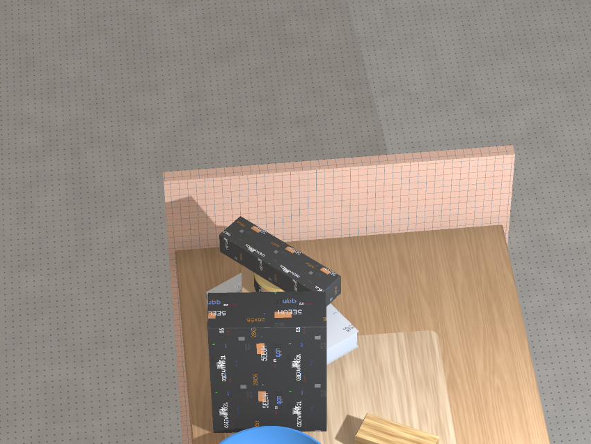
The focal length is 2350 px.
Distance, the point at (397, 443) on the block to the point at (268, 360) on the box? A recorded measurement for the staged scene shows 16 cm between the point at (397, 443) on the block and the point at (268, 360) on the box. 16 cm
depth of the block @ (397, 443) Roughly 235 cm
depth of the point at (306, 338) Roughly 229 cm
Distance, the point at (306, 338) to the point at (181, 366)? Roughly 45 cm
